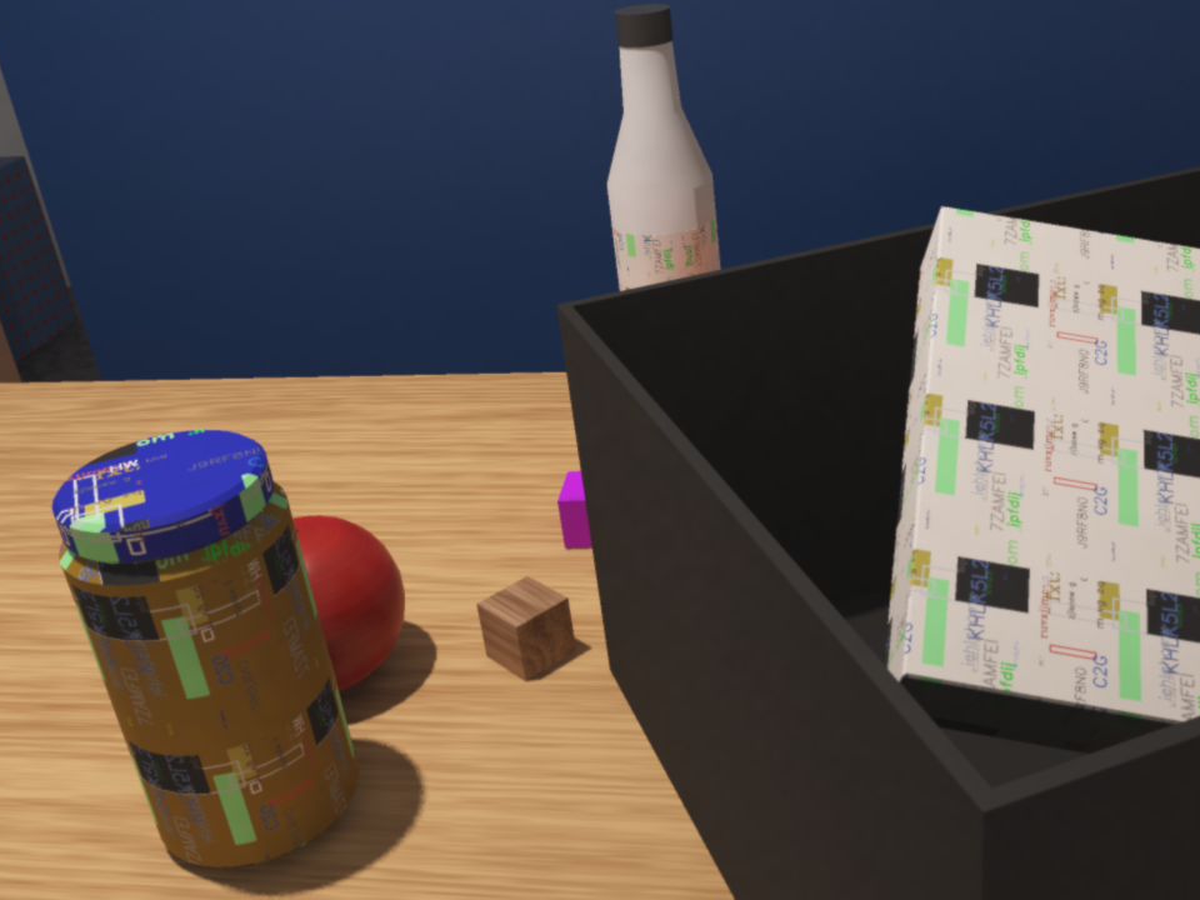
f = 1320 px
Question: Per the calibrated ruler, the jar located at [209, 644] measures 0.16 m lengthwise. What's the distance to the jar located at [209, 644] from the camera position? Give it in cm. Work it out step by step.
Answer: Physical size = 16.0 cm (your figure)
Endpoints: (143, 440), (282, 855)
Apparent size = sqrt((282 - 143)^2 + (855 - 440)^2) = 438 px
Distance from the camera = focal length * physical size / apparent size = 1320 * 16.0 / 438 = 48.2 cm
